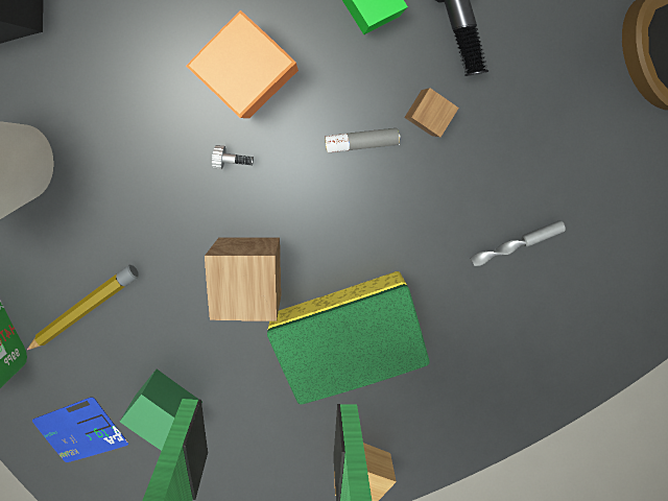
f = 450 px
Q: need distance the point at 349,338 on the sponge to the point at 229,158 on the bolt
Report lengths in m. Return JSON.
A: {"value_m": 0.13}
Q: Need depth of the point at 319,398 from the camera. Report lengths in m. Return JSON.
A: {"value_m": 0.28}
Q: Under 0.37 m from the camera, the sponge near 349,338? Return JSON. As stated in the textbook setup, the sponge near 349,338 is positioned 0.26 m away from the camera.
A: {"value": true}
